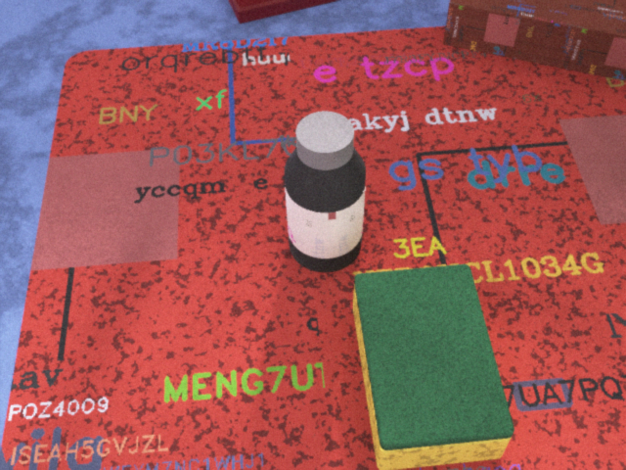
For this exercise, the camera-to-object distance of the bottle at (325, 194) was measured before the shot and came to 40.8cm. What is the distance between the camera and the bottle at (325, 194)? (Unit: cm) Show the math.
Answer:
Depth ≈ 40.8 cm (given)
There's nothing to calculate: the depth is 40.8 cm.
